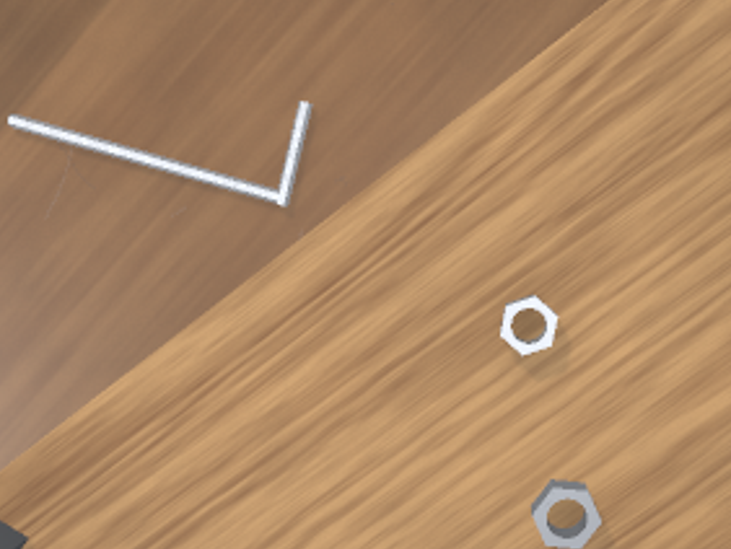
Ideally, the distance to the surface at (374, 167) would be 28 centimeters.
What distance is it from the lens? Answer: around 31.1 centimeters
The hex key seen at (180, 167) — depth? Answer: around 31.4 centimeters
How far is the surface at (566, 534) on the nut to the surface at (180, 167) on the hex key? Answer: around 16.4 centimeters
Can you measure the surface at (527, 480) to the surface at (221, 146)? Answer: around 14 centimeters
